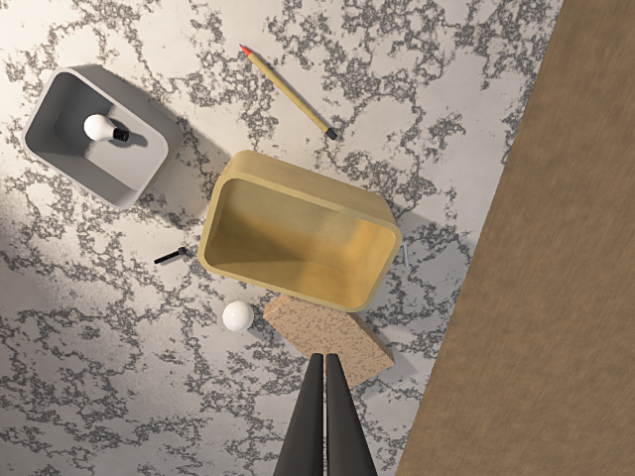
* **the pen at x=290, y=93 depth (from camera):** 0.4 meters
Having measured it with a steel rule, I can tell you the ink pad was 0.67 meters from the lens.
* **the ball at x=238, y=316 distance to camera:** 0.49 meters
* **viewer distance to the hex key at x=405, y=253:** 0.49 meters
